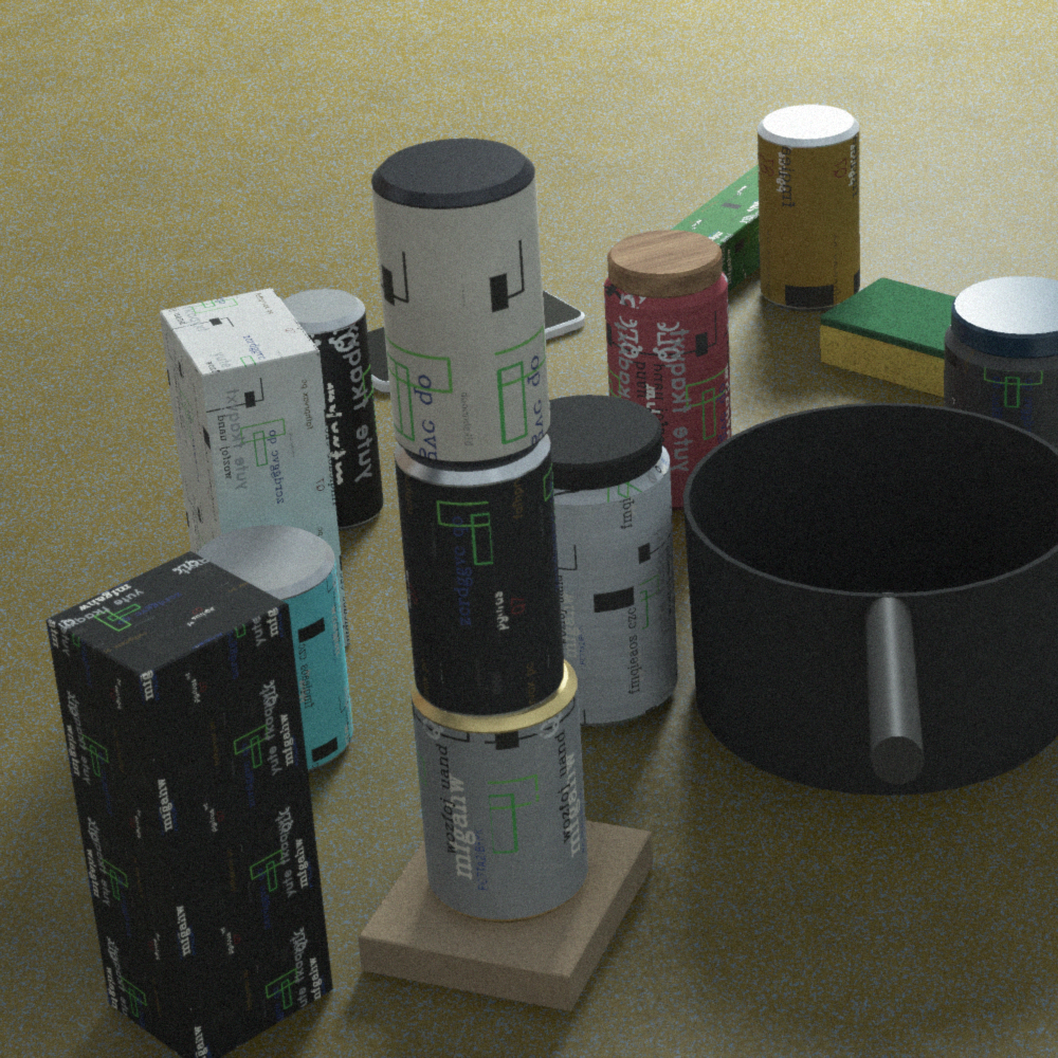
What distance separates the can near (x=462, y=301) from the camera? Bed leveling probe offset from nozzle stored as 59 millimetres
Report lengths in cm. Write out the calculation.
True span ≈ 6.5 cm
Endpoints: (382, 307), (542, 298)
Span in the image = √((542 − 382)² + (307 − 298)²) = 160 px
Focal length ≈ 2840 px
Distance from the camera = focal length × true span / span in the image = 2840 × 6.5 / 160 = 115.4 cm
